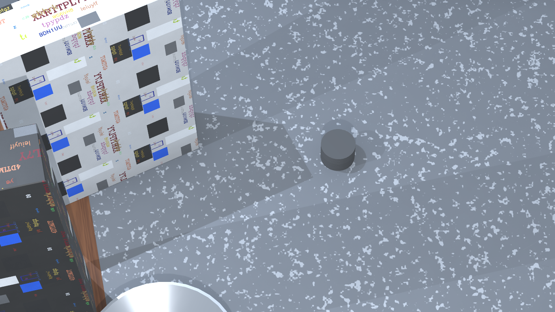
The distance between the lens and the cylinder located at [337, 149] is 134.8 centimetres.
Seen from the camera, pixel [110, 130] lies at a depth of 126.7 centimetres.
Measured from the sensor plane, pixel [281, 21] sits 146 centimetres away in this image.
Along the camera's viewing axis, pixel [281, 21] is 146 centimetres out.
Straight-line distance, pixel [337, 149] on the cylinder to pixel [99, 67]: 29.8 centimetres.
